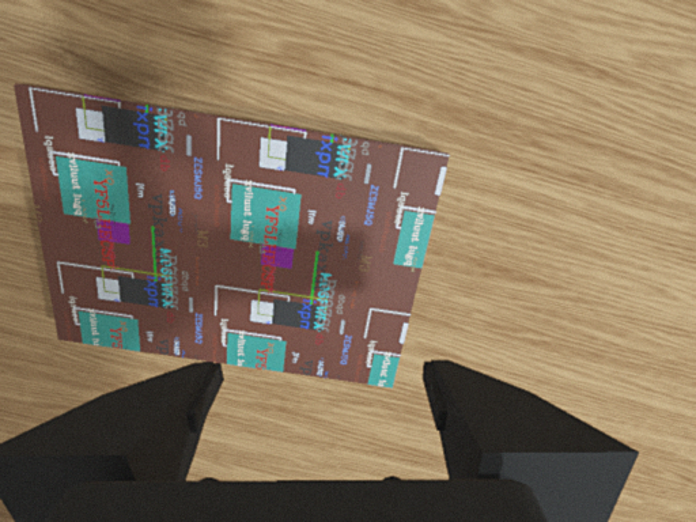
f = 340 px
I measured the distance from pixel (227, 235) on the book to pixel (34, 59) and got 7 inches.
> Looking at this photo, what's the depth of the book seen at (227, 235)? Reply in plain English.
The camera is 10.2 inches from the book seen at (227, 235).
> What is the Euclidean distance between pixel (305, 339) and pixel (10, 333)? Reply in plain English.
Straight line: 11.1 inches.
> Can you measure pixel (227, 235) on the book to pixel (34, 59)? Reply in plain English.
I'll go with the given 7 inches.
